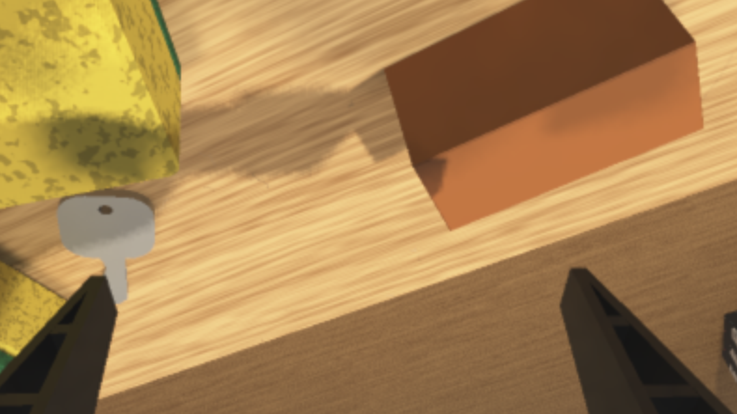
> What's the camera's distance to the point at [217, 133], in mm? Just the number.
187
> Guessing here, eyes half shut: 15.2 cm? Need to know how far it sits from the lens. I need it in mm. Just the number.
187
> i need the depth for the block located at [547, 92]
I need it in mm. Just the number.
152
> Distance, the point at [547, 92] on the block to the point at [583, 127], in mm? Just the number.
12
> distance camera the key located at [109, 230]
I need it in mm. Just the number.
202
